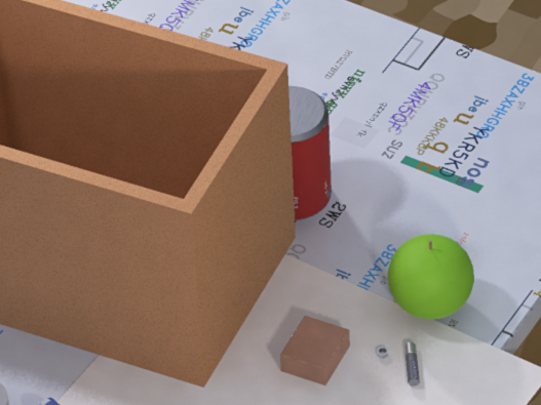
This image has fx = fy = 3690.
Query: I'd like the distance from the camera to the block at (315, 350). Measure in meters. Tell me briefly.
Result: 3.27 m.
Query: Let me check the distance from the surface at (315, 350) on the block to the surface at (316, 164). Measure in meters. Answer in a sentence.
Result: It comes to 0.19 m.
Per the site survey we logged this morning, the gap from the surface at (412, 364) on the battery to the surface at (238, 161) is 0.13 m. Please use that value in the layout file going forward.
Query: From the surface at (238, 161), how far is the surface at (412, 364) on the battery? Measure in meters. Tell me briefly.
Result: Straight line: 0.13 m.
